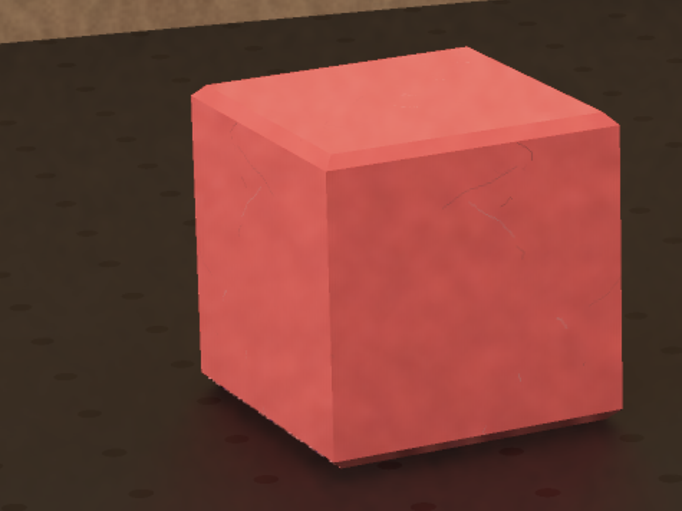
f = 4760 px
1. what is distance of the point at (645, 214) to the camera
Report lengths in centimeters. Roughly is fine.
Estimated at 60 cm.
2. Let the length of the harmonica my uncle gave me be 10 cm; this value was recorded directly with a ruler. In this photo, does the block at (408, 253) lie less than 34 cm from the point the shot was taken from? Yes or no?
no
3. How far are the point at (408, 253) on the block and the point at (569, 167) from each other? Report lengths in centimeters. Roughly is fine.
Just about 2 cm.
